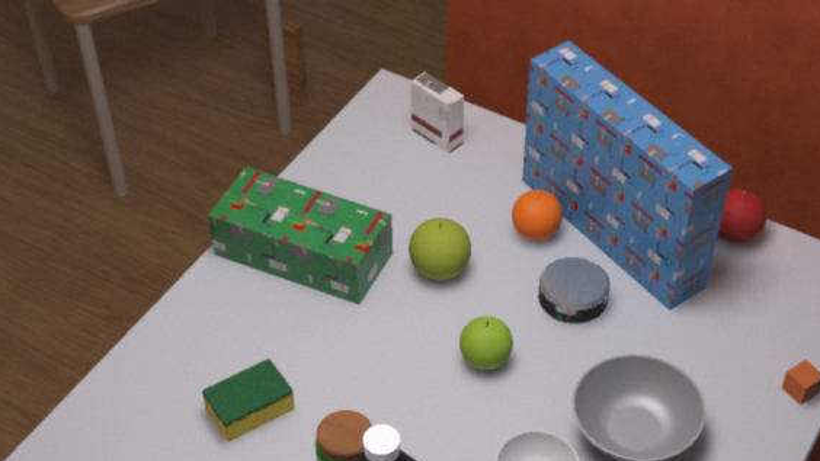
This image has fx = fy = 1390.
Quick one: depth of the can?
1.66 metres.
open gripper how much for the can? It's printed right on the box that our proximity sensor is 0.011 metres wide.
0.08 metres.
